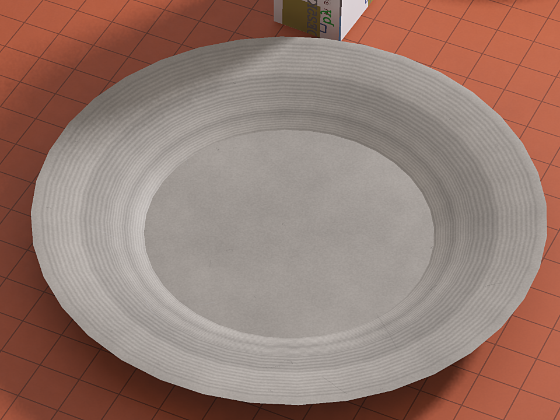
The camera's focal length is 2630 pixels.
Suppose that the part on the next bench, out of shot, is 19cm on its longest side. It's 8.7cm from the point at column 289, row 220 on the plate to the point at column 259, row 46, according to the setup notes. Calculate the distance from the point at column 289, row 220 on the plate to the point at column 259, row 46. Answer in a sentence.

Measured in 3D, the distance from the point at column 289, row 220 on the plate to the point at column 259, row 46 is 8.7cm.

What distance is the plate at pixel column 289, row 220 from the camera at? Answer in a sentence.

Measured from the camera, the plate at pixel column 289, row 220 is 99.4cm away.

